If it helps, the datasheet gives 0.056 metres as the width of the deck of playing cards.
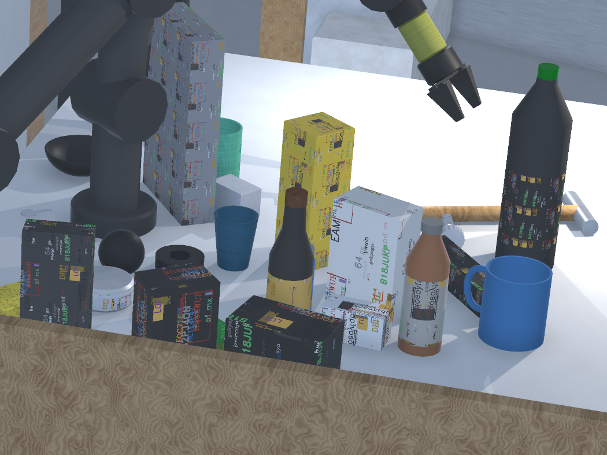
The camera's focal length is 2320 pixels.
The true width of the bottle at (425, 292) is 0.06 metres.
